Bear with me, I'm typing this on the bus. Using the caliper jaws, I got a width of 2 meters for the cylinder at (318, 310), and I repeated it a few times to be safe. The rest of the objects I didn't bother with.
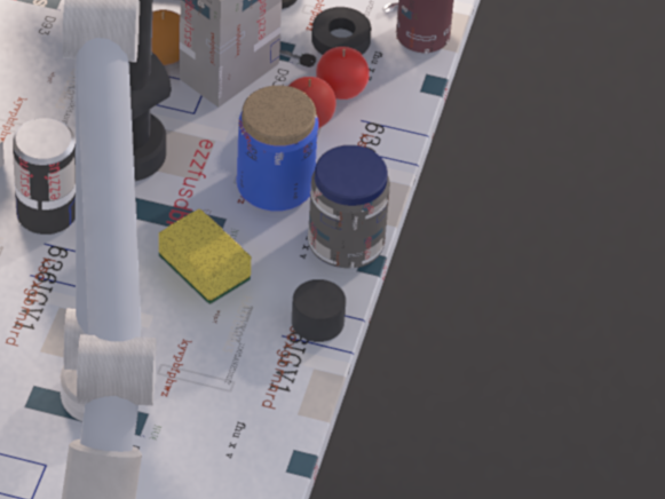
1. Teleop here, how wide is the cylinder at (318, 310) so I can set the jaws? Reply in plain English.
Roughly 0.05 meters. The 2 meters figure must have the wrong number or unit.
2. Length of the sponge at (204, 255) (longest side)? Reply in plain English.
That's around 0.1 meters.
